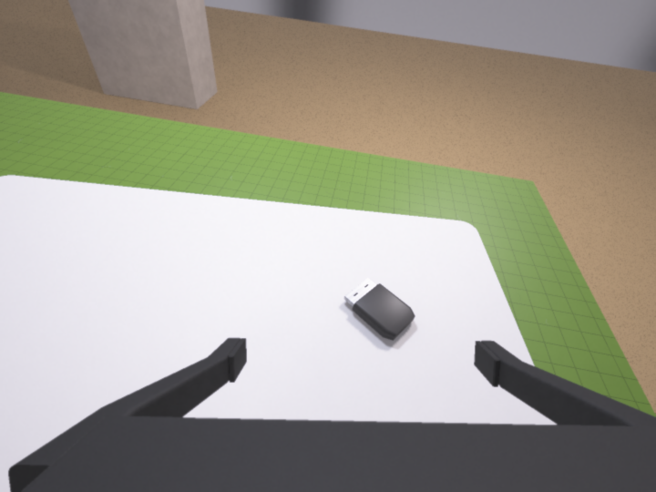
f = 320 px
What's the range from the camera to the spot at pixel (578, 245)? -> 136.5 cm
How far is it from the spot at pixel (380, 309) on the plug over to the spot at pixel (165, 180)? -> 23.9 cm
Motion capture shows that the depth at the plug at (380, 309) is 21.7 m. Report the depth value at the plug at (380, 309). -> Roughly 21.7 cm. The 21.7 m figure must have the wrong number or unit.
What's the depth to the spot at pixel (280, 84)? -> 236.3 cm
